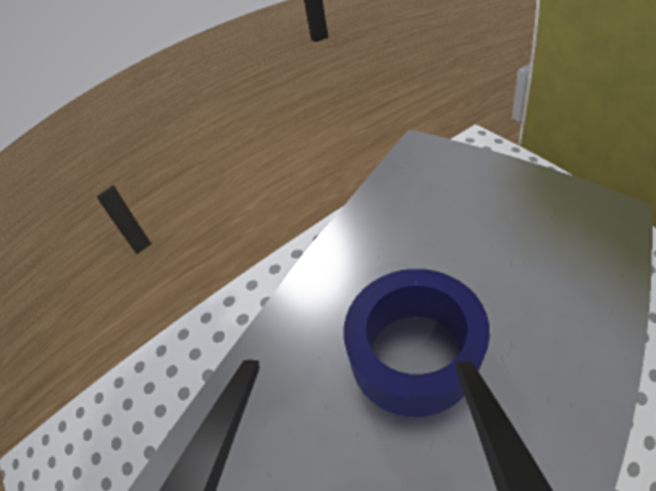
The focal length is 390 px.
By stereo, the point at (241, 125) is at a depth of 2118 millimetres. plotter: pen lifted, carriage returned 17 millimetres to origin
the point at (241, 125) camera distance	2118 millimetres
